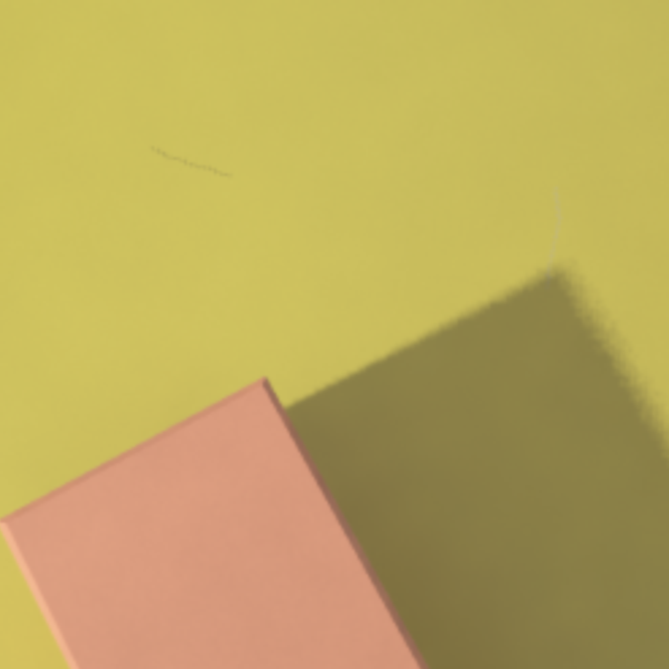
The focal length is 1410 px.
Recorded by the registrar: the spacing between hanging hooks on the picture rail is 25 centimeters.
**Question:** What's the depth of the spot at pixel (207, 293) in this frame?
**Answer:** 21.6 centimeters

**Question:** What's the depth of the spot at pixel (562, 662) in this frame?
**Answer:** 20.6 centimeters

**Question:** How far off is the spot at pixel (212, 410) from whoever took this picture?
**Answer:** 17.6 centimeters

